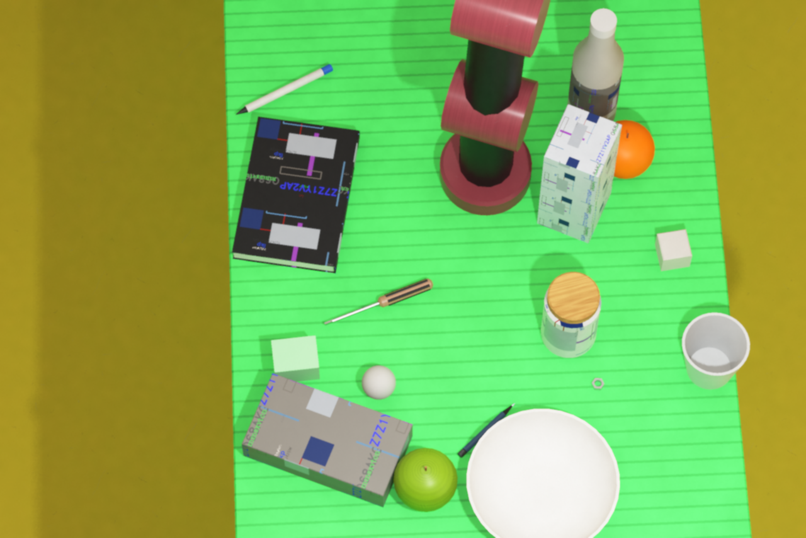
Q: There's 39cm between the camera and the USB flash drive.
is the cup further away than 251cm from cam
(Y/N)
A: Y
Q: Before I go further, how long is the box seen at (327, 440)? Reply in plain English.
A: The true length of the box seen at (327, 440), not its pixel size, is 17cm.
